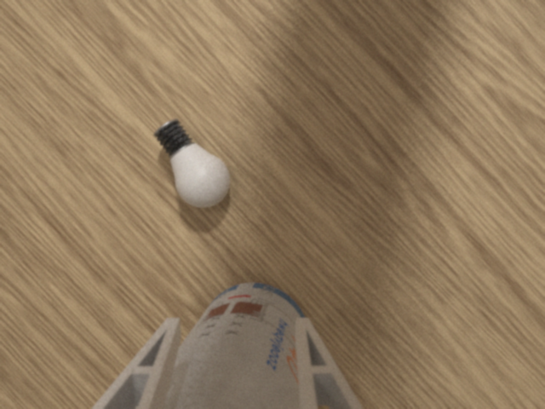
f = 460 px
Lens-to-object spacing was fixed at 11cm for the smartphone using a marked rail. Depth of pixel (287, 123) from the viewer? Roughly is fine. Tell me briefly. 22cm, roughly.
